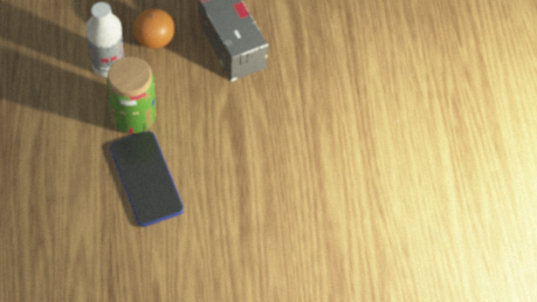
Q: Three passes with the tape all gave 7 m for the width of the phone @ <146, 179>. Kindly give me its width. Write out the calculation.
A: 7 m can't be right, so I'll go by the picture.
Distance from the camera ≈ 177.5 cm
Opposite edges: (124, 187), (169, 170)
Span in the image = √((169 − 124)² + (187 − 170)²) = 48 px
Focal length ≈ 1140 px
Real span = distance from the camera × span in the image ÷ focal length = 177.5 × 48 ÷ 1140 = 7.5 cm
